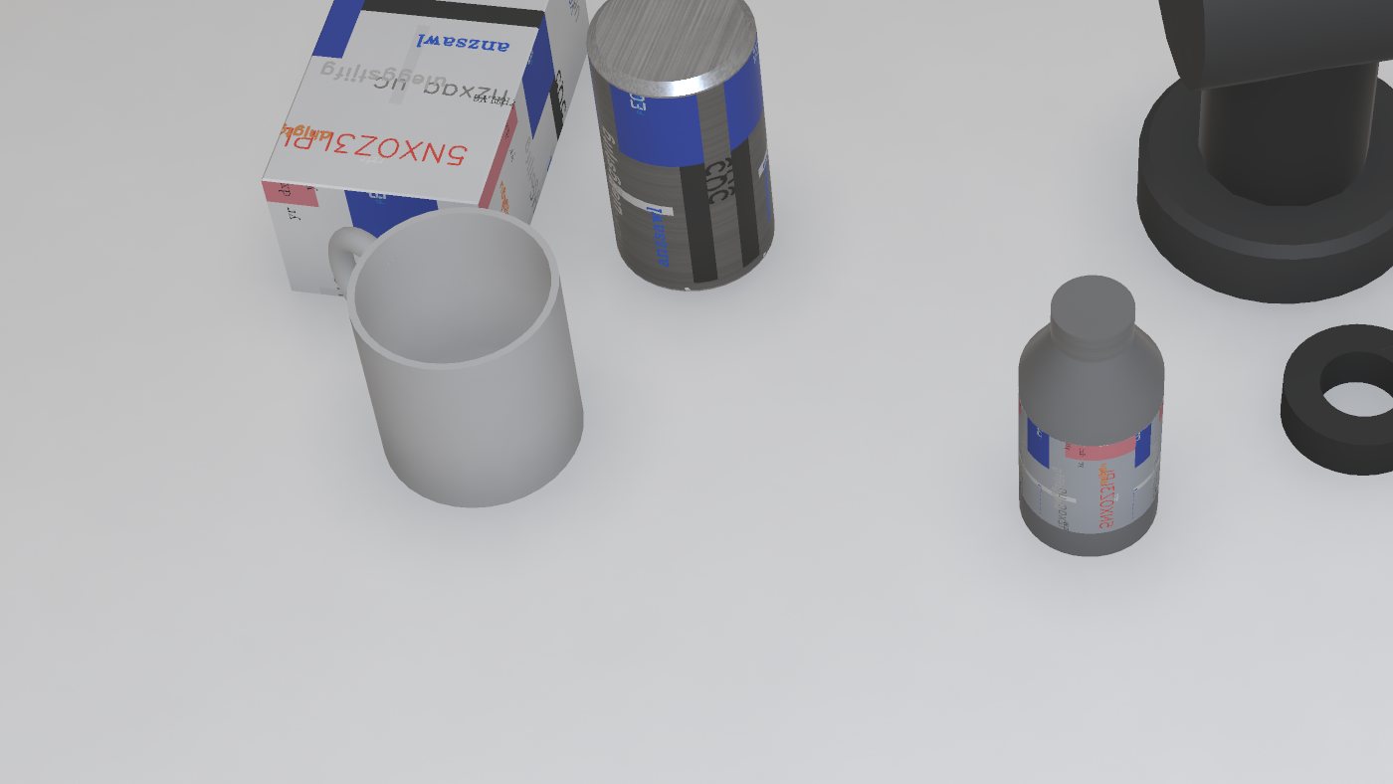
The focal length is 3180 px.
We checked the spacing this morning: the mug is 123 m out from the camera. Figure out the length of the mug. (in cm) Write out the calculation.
123 m can't be right, so I'll go by the picture.
Distance from the camera: about 123.0 cm
Edges: (434, 211), (488, 507)
Size in the image = sqrt((488 - 434)^2 + (507 - 211)^2) = 301 px
Physical size = distance from the camera * size in the image / focal length = 123.0 * 301 / 3180 = 11.6 cm
